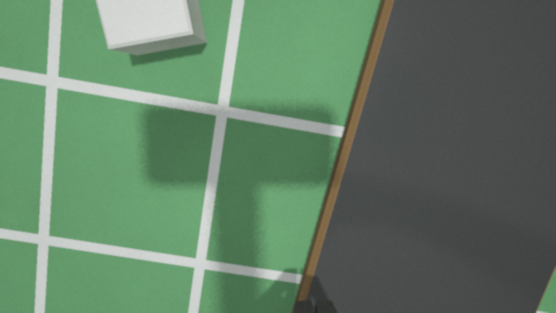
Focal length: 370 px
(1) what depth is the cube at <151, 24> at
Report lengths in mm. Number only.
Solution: 87
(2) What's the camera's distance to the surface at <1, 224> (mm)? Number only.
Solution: 118
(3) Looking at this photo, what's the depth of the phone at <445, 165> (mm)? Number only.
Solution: 108
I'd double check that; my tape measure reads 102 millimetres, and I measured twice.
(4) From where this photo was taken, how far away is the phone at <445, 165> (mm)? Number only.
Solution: 102
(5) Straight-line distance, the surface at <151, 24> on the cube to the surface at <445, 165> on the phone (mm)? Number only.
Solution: 84
